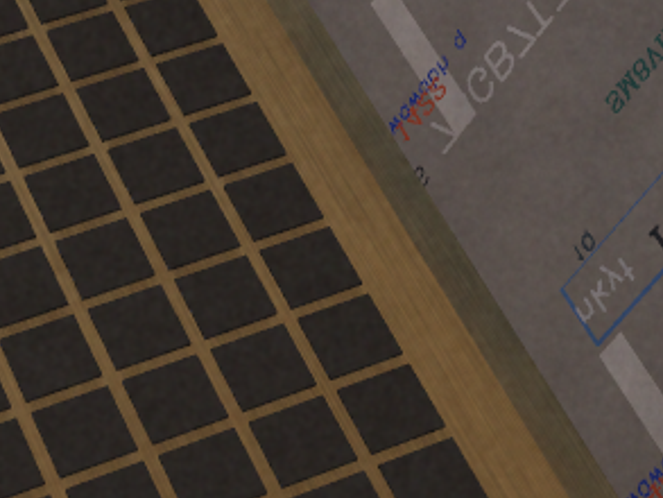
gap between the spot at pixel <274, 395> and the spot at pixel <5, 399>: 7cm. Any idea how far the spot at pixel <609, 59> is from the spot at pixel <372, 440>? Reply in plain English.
In the real scene, the spot at pixel <609, 59> and the spot at pixel <372, 440> are separated by 11.5cm, point to point.
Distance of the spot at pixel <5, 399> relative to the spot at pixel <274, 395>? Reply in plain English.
The spot at pixel <274, 395> and the spot at pixel <5, 399> are 7cm apart.
